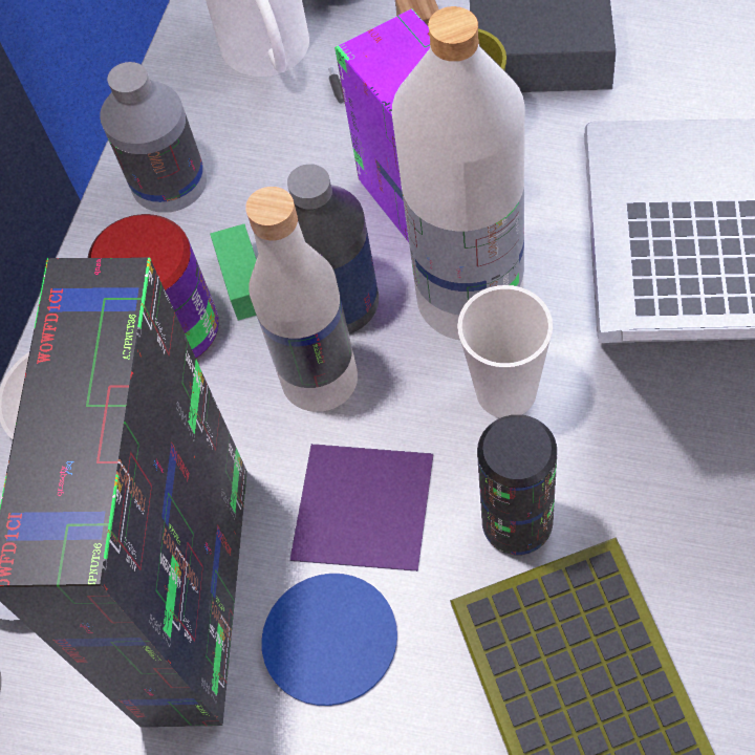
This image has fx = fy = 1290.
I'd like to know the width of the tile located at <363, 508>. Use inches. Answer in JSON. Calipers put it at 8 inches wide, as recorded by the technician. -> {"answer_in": 8}
